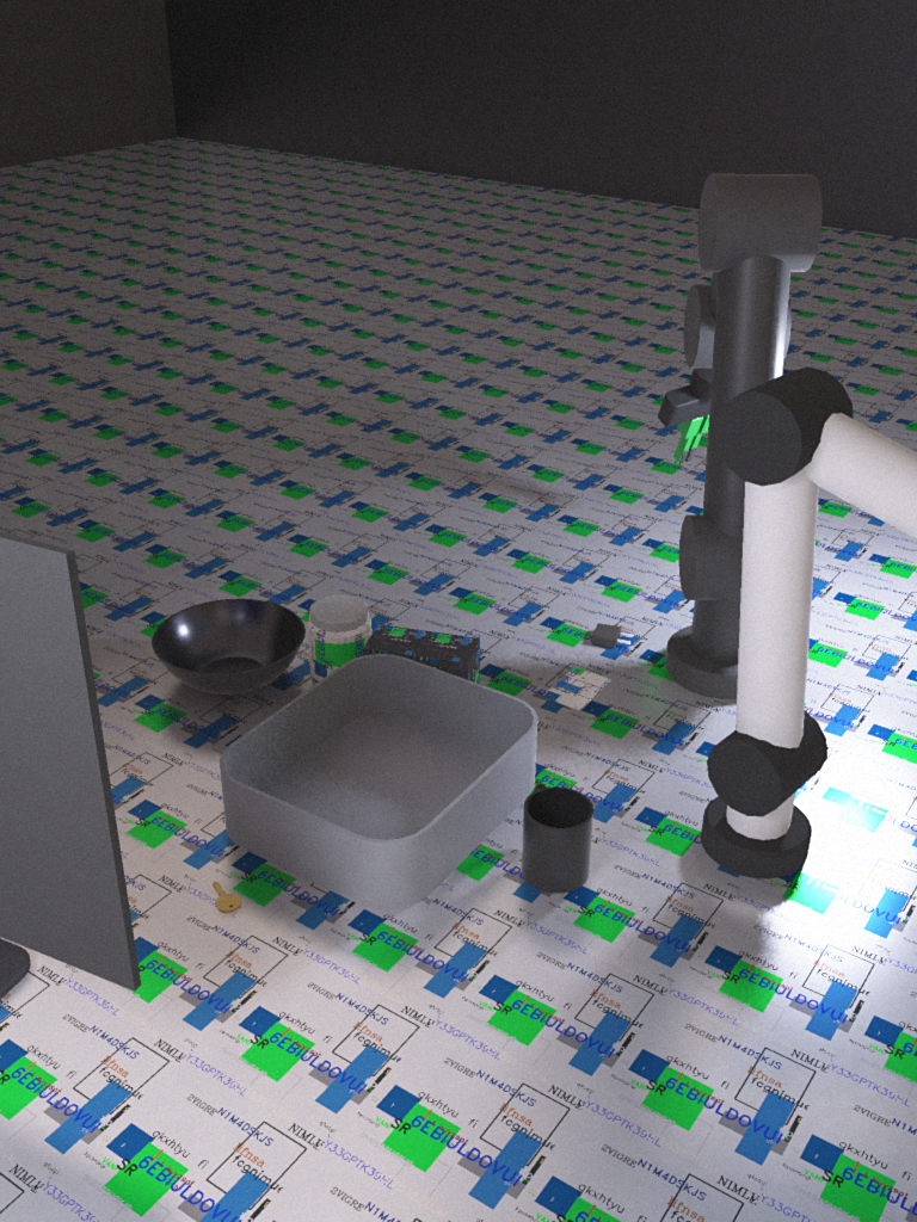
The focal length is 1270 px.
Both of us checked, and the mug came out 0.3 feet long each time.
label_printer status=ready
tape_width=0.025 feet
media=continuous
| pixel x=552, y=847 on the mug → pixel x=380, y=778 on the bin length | 0.8 feet. |
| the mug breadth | 0.2 feet. |
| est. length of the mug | 0.3 feet. |
